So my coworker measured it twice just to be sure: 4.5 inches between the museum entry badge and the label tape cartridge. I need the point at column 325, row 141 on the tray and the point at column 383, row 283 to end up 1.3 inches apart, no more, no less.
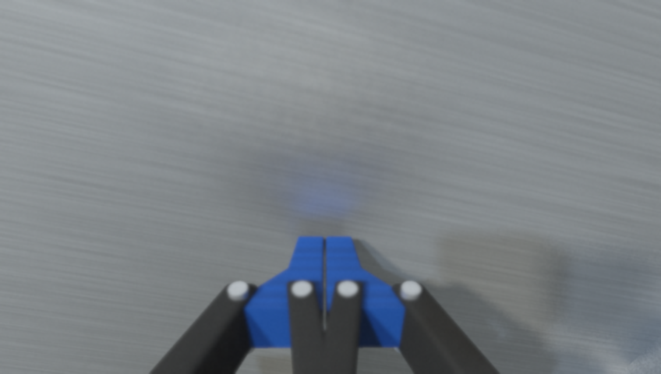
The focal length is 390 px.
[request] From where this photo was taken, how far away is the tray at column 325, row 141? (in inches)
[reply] 4.1 inches
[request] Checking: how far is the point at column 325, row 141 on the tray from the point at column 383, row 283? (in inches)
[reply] 1.6 inches
